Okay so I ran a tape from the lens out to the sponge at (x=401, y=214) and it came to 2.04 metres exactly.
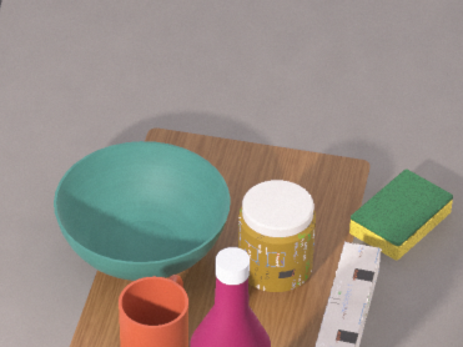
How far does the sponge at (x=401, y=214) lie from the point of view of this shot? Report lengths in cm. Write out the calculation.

Distance = 204.0 cm (given)
So the depth is 204.0 cm.
